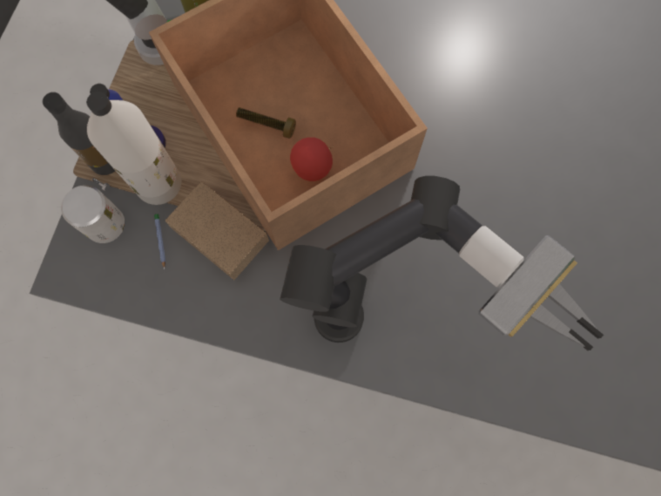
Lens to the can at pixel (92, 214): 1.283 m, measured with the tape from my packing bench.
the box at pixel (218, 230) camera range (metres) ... 1.349
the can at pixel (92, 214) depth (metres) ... 1.283
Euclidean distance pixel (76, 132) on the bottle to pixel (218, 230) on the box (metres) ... 0.346
